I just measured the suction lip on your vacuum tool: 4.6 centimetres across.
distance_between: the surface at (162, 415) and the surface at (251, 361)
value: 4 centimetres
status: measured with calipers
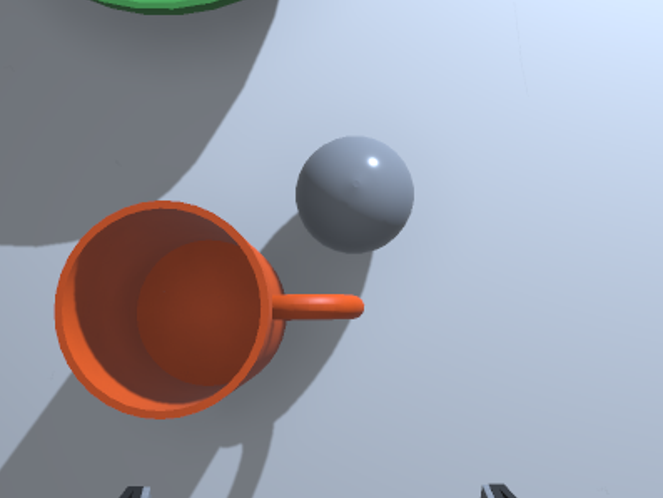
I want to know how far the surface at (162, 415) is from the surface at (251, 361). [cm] 4
